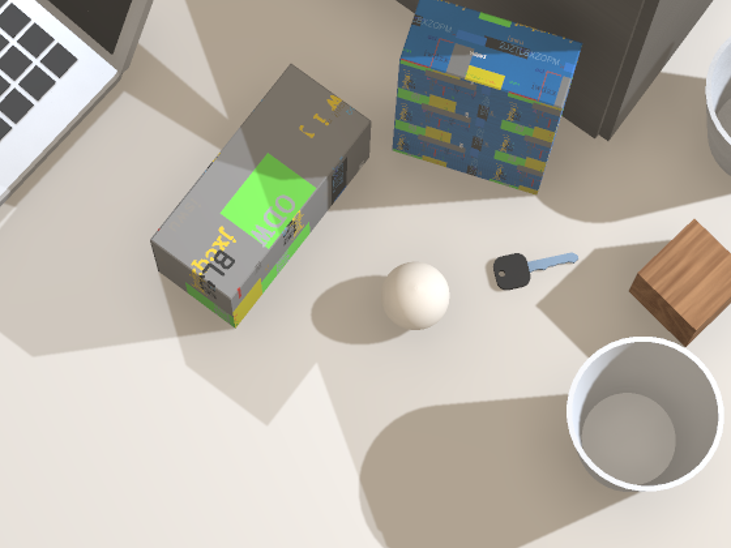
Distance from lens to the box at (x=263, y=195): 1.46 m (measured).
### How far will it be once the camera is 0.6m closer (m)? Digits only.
0.86

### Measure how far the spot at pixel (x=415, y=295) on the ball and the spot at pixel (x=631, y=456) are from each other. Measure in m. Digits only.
0.16

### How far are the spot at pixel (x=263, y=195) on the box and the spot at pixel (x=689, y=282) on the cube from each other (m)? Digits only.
0.25

